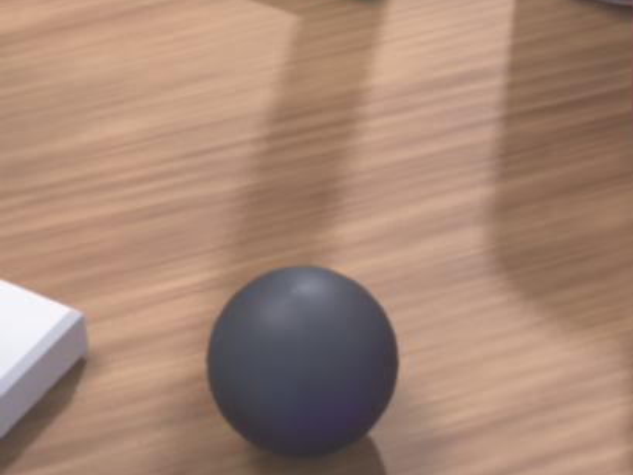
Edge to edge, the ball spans 1.6 in.
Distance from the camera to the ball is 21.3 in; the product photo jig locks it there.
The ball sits 21.3 in from the camera.
